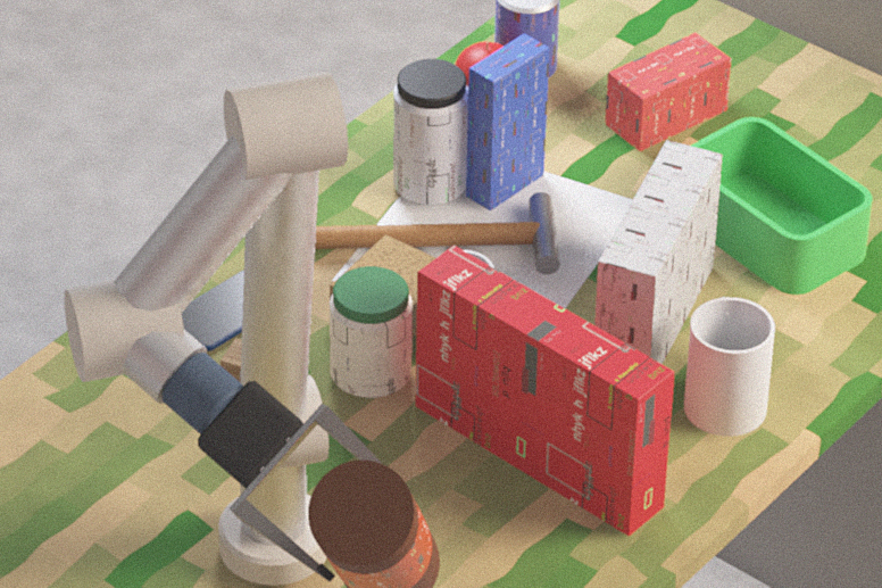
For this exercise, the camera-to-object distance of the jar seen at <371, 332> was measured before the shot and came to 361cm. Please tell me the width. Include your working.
Depth = 361.0 cm (from the question)
Opposite edges: (330, 332), (410, 332)
Apparent size = 410 - 330 = 80 px
Focal length ≈ 3490 px
True size = depth * apparent size / focal length = 361.0 * 80 / 3490 = 8.3 cm
